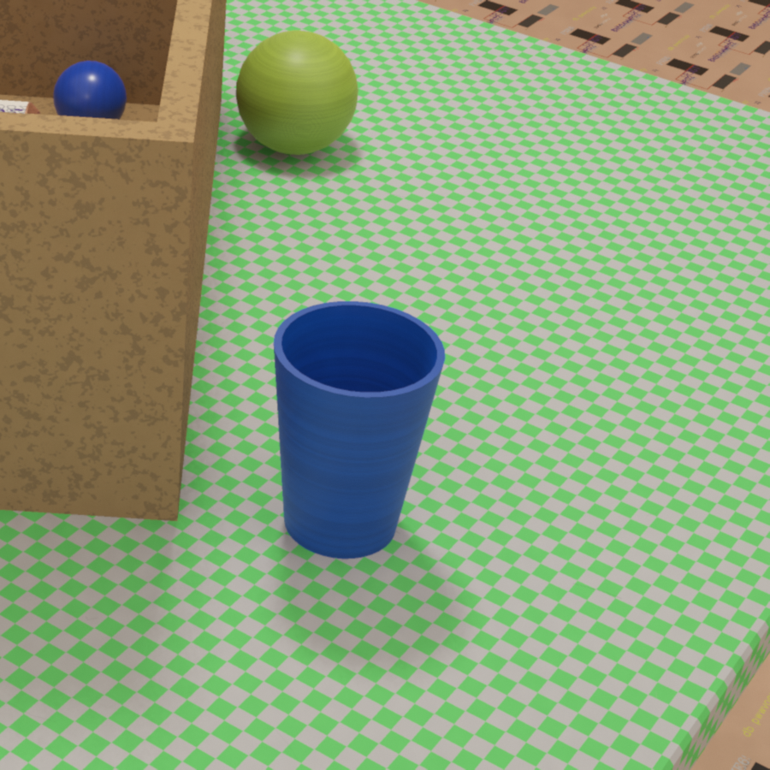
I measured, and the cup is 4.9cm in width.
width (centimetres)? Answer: 4.9
